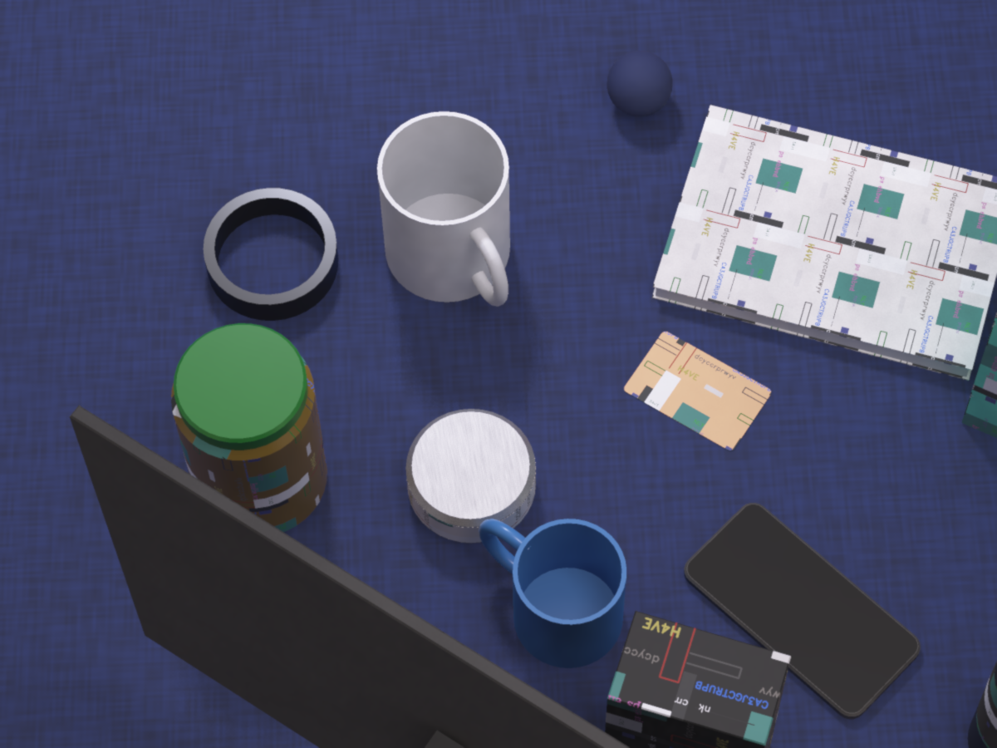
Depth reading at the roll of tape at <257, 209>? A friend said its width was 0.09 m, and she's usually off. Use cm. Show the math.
Physical span ≈ 9.0 cm
Edge pixels: (205, 262), (335, 246)
Span in the image = √((335 − 205)² + (262 − 246)²) = 131 px
Focal length ≈ 2790 px
Depth = focal length × physical span ÷ span in the image = 2790 × 9.0 ÷ 131 = 191.7 cm
